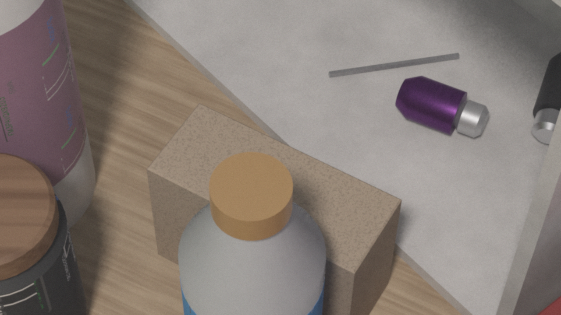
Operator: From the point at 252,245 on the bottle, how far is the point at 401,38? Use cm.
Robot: About 25.5 centimetres.
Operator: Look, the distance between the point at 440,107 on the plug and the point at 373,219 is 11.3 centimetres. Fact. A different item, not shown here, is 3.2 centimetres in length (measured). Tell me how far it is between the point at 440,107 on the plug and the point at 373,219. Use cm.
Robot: 11.3 centimetres.
